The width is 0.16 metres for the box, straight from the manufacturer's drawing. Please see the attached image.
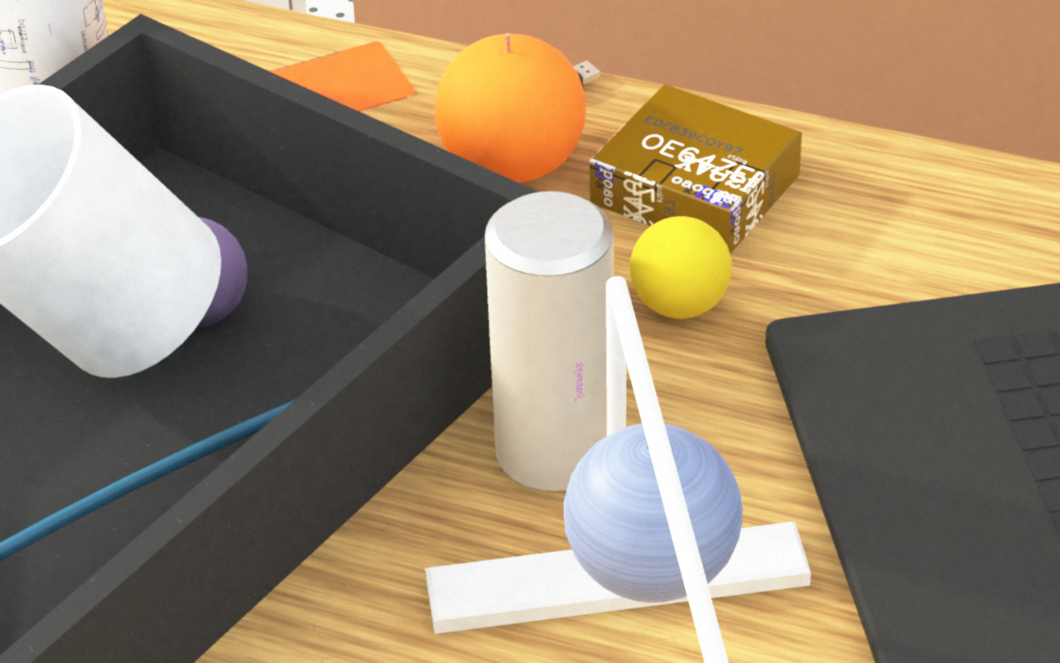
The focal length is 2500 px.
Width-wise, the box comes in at 0.16 metres.
